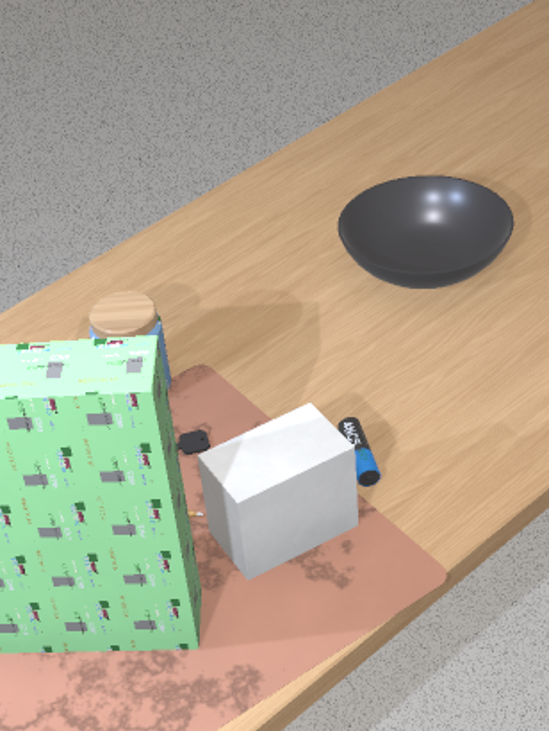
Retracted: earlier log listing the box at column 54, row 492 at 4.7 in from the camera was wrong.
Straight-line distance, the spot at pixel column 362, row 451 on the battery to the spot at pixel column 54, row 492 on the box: 13.3 in.
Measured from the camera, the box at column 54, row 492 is 35.8 in away.
